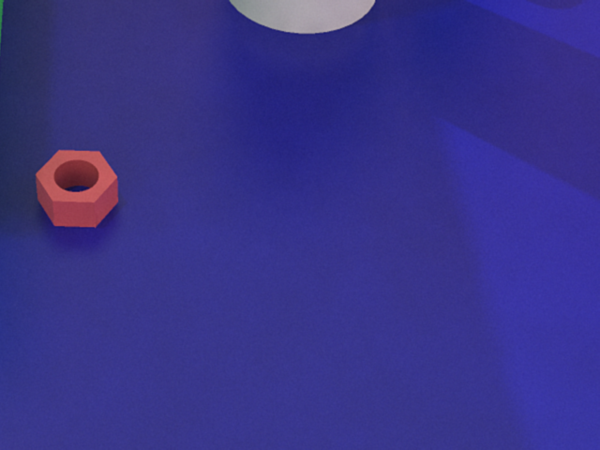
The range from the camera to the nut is 366mm.
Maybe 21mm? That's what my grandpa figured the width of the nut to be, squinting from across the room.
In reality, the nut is 22mm wide.
